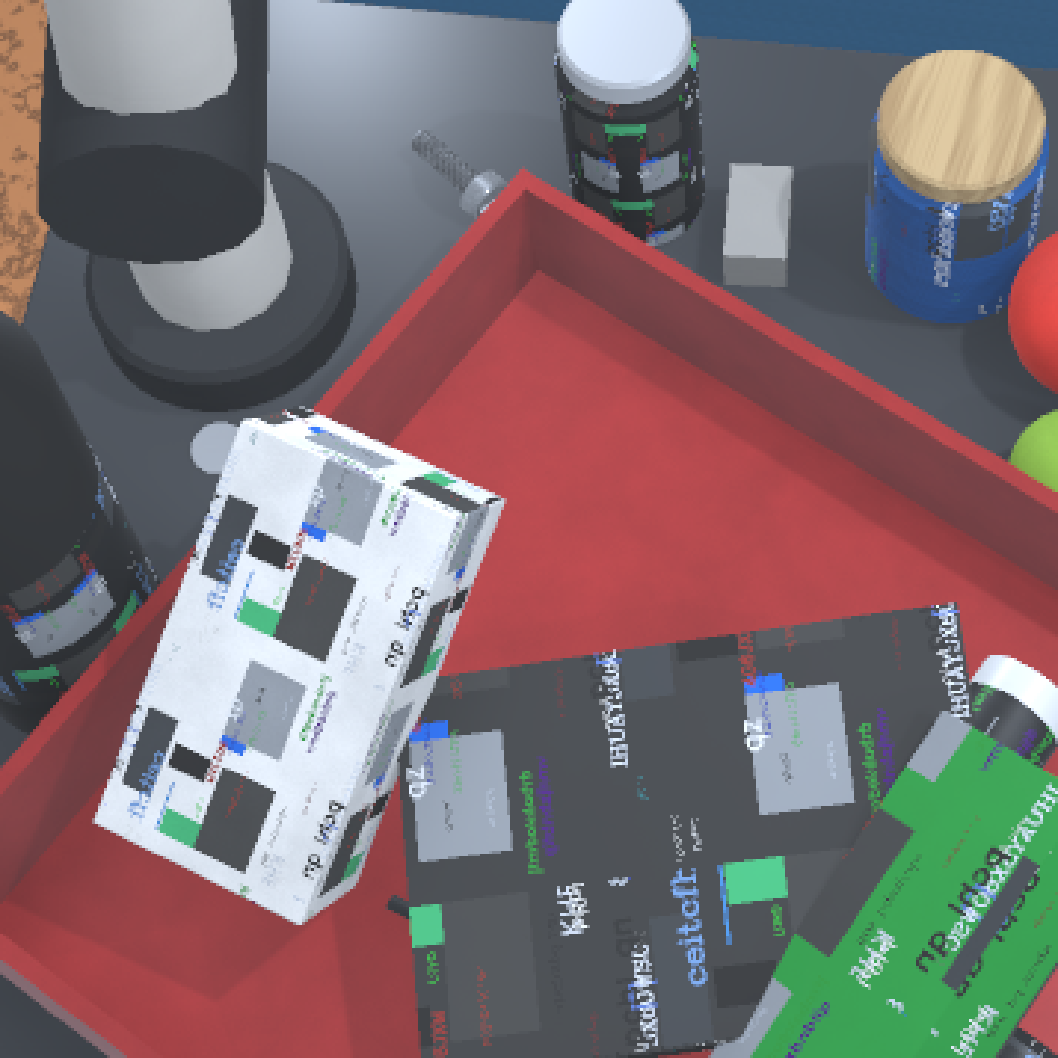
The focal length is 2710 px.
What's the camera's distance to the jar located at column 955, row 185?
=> Approx. 114.8 cm
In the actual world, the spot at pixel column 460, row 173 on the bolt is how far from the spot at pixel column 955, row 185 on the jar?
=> Approx. 25.7 cm
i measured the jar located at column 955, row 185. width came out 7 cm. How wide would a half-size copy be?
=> 3.5 cm
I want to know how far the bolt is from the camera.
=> Approx. 120.7 cm
